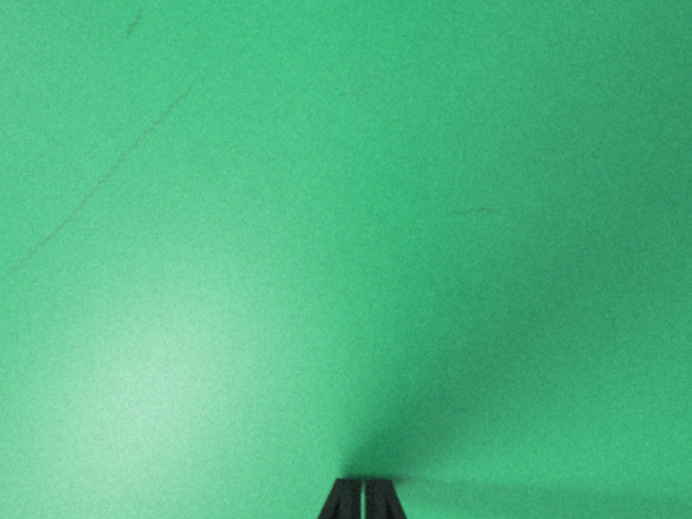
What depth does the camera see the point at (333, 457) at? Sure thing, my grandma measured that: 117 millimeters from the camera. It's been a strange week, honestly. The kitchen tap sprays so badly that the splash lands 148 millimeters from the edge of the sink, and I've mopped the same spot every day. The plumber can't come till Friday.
117 millimeters
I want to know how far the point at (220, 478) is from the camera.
About 122 millimeters
